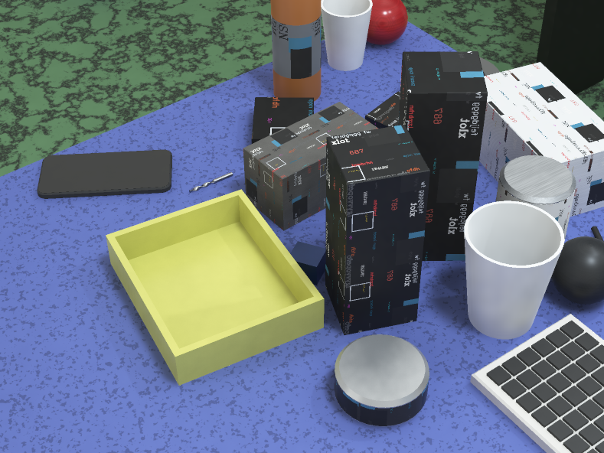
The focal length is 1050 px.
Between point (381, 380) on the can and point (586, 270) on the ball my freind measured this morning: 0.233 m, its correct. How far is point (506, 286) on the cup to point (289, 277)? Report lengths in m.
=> Straight line: 0.22 m.
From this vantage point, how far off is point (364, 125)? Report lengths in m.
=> 1.146 m.
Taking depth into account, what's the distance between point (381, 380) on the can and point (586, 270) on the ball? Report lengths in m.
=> It comes to 0.233 m.
